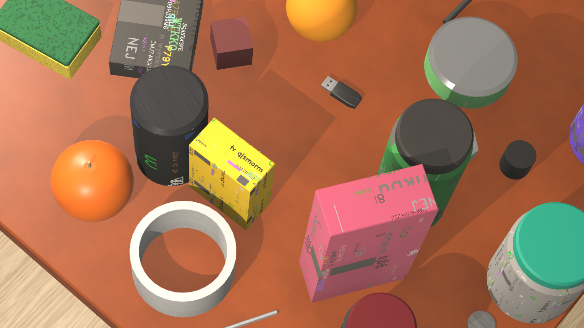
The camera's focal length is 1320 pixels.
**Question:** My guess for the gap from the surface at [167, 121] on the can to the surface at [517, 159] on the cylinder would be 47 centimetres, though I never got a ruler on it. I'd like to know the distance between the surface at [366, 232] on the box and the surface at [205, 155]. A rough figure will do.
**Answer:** 17 centimetres

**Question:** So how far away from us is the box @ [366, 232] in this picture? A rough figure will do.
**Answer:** 103 centimetres

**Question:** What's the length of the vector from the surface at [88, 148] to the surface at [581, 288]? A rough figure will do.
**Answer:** 44 centimetres

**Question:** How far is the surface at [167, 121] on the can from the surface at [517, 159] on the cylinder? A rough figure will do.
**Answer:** 33 centimetres

